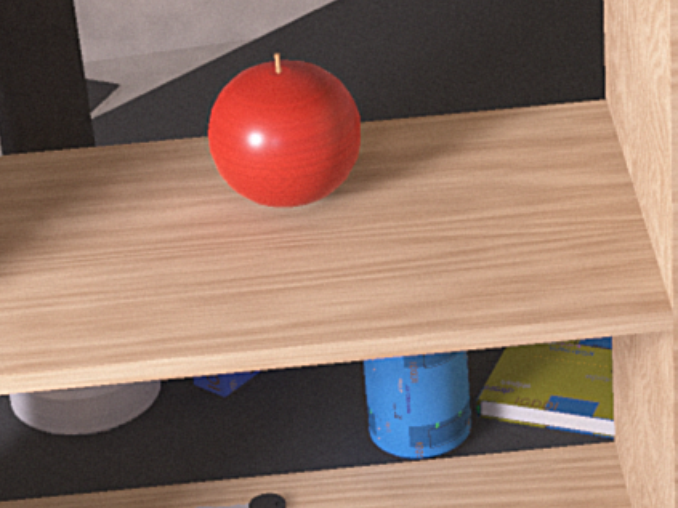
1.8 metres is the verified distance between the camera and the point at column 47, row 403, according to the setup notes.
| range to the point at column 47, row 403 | 1.8 metres |
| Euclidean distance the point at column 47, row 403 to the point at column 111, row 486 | 0.08 metres |
